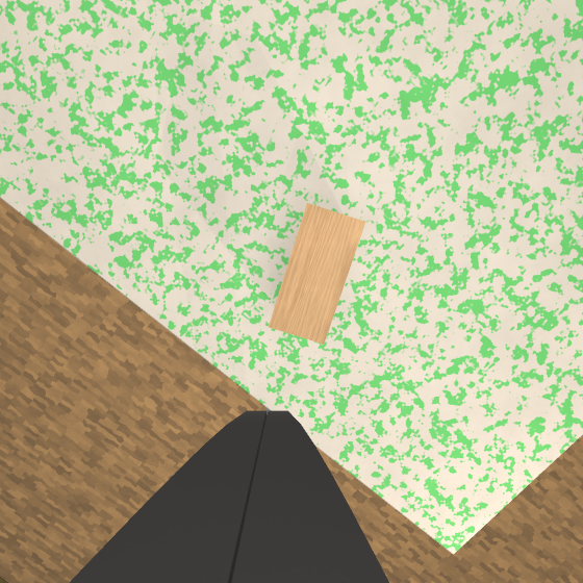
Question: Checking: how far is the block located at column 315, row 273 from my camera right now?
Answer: Looks like 10.5 inches.

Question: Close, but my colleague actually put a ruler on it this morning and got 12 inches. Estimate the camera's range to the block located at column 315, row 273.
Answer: It's 12 inches.

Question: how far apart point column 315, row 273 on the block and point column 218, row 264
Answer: It comes to 6.1 inches.

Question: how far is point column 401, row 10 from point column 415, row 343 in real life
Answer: 15.7 inches

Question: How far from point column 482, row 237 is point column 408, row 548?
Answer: 69.1 inches

